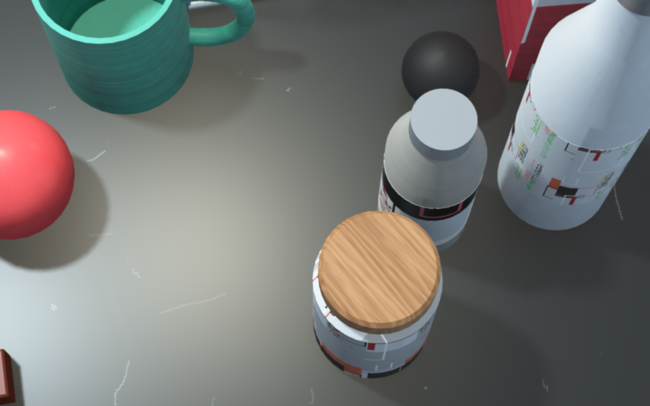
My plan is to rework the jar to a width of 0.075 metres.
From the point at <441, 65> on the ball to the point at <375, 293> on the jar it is 0.159 metres.
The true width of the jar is 0.059 metres.
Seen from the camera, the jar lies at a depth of 0.571 metres.
